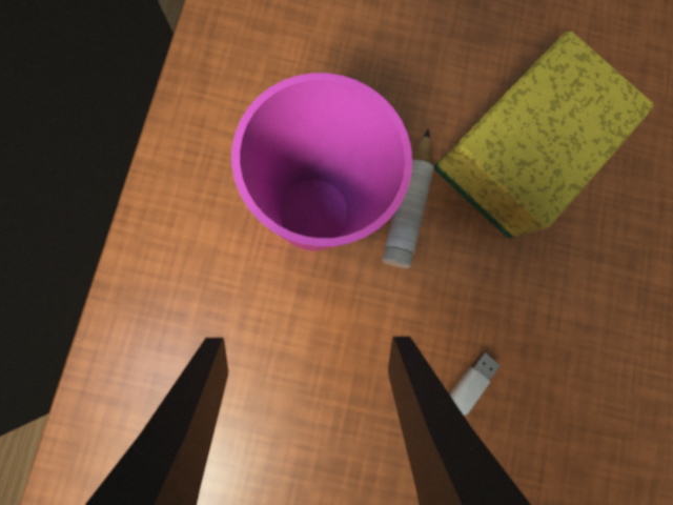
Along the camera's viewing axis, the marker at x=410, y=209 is 212 mm out.
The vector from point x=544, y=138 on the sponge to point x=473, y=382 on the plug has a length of 150 mm.
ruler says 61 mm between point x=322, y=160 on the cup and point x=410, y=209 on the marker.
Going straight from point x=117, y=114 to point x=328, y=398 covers 624 mm.
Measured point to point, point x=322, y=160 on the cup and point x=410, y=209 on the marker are 61 mm apart.
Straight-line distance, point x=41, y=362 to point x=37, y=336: 56 mm.
